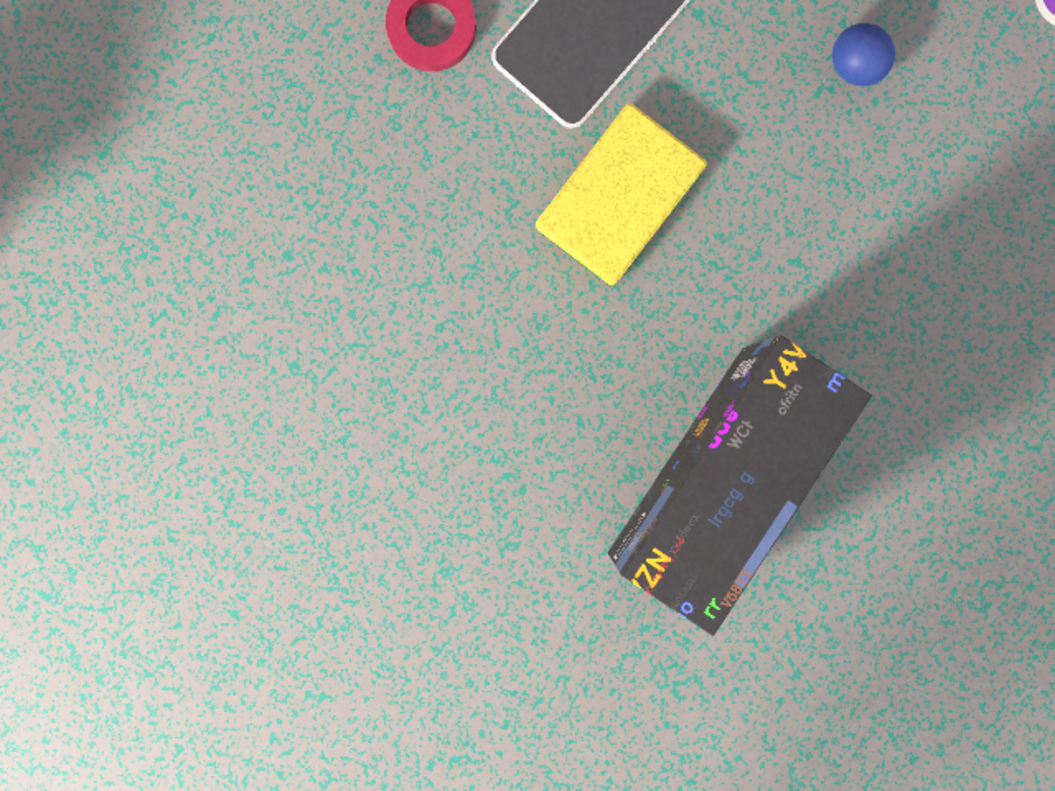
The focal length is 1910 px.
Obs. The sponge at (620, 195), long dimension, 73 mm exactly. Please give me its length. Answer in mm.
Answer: 73 mm
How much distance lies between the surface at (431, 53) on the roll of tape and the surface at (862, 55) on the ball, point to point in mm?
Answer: 198 mm
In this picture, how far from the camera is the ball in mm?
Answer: 870 mm
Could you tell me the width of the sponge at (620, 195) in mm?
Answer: 46 mm
